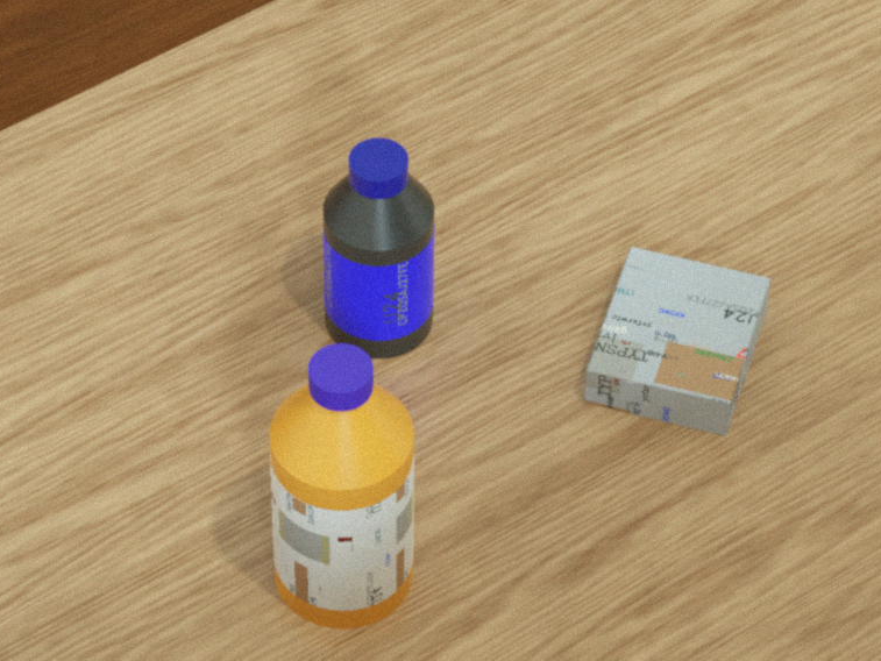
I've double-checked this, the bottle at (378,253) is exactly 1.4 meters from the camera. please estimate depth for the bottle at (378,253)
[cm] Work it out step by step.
Depth ≈ 140.0 cm (from the question)
There's nothing to calculate: the depth is 140.0 cm.
